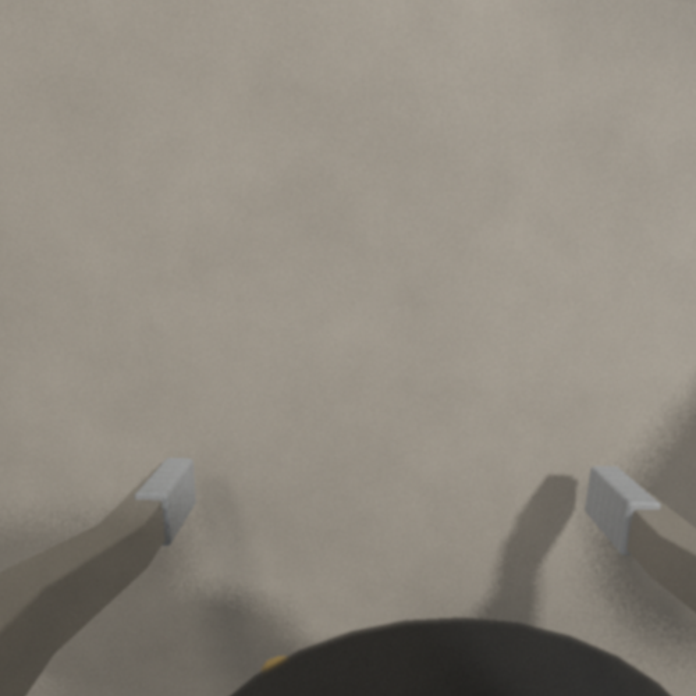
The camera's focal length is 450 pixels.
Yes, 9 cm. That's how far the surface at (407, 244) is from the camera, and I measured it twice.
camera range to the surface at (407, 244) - 9 cm.
